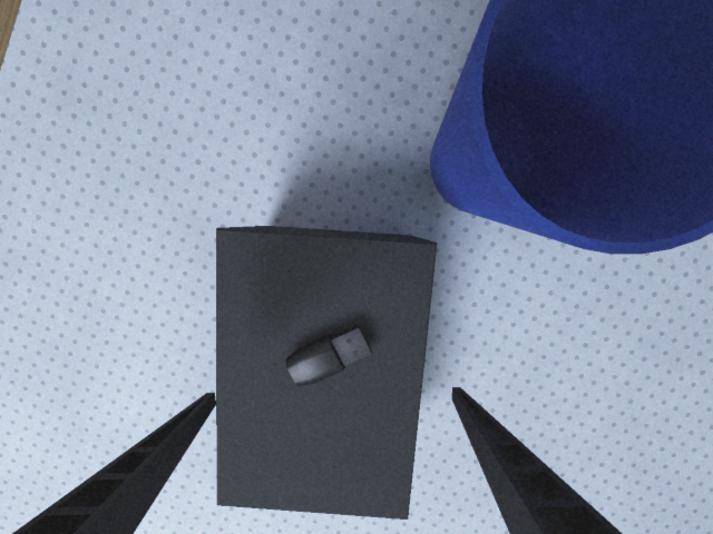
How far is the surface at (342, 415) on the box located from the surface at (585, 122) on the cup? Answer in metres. 0.165
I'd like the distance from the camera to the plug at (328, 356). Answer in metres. 0.114
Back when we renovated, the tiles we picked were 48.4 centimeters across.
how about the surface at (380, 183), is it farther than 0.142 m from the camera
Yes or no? yes
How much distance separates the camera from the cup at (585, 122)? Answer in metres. 0.135
